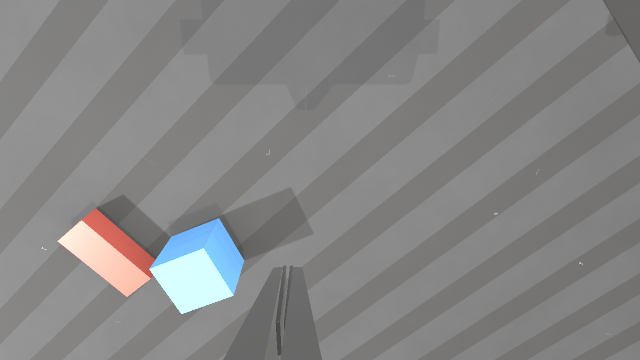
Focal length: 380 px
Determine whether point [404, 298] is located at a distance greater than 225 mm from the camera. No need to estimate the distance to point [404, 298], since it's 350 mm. yes
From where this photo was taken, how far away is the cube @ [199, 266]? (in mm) 281 mm
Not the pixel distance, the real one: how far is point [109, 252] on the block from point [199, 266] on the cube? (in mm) 84 mm
